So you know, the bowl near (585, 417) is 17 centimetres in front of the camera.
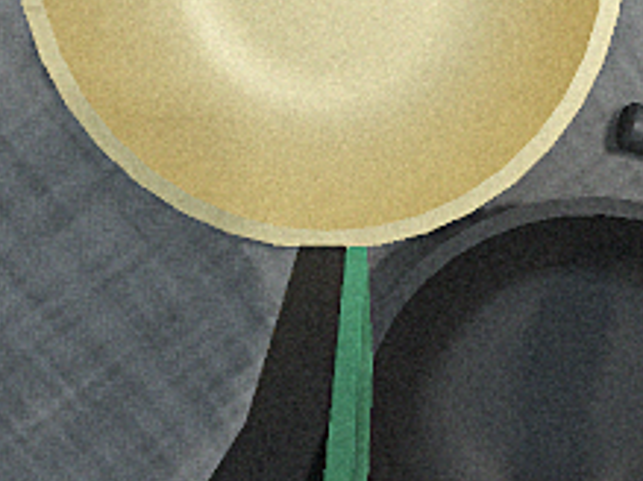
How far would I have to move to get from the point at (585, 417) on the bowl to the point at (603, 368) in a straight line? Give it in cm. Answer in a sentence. I get 1 centimetre.
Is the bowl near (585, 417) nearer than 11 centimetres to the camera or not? no
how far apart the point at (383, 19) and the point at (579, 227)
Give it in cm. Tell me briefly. Straight line: 5 centimetres.
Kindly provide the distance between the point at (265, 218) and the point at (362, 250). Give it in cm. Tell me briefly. 5 centimetres
